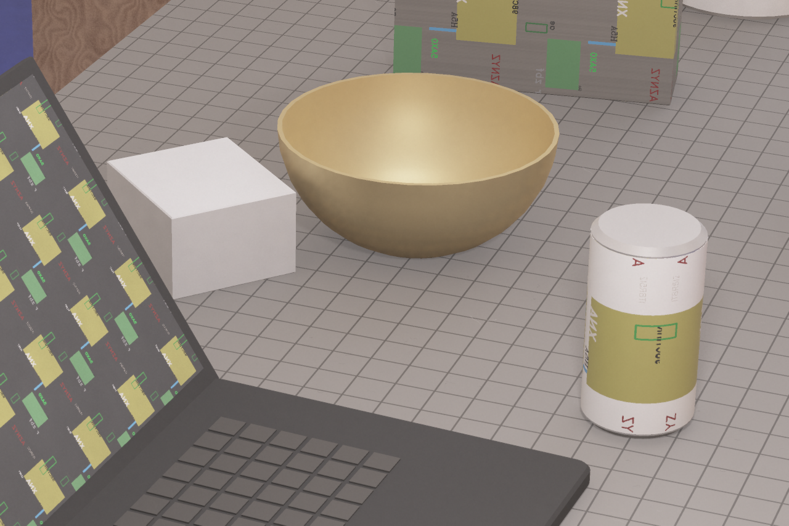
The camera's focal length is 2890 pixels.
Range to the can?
Approximately 162 centimetres

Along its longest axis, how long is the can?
Approximately 13 centimetres

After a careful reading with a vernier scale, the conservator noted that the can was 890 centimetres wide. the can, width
I think there's been a mix-up: it looks like 6 centimetres, not 890 centimetres.

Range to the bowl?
Approximately 195 centimetres

